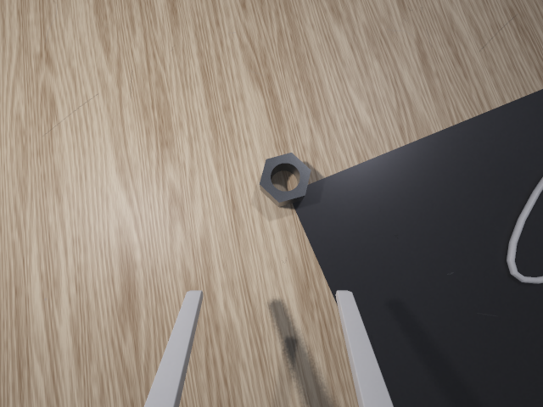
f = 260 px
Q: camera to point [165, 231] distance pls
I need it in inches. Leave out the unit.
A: 7.4
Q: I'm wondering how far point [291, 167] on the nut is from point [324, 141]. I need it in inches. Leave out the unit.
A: 1.5
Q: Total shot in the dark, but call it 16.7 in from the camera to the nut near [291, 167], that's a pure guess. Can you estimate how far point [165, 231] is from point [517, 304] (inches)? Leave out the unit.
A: 9.9
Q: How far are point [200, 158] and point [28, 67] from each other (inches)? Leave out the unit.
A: 6.5
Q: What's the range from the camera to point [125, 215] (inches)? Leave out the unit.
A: 7.5
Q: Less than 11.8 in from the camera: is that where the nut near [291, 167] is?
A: yes
